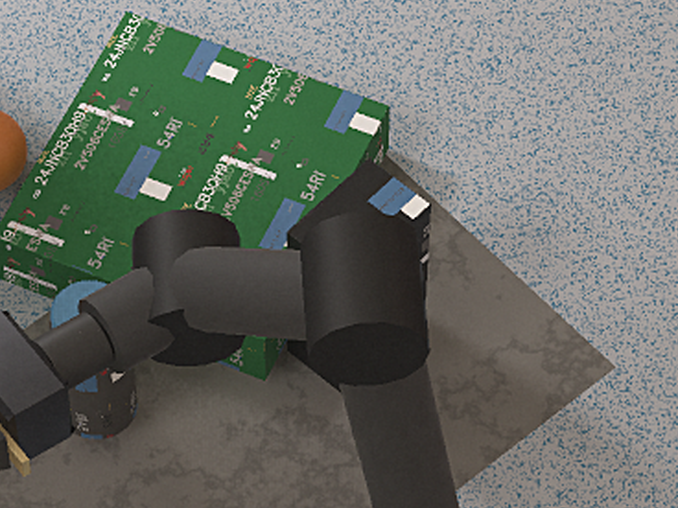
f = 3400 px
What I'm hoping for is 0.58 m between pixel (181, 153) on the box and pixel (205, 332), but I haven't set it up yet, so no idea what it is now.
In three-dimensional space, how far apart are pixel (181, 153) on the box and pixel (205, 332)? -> About 0.47 m, straight-line.
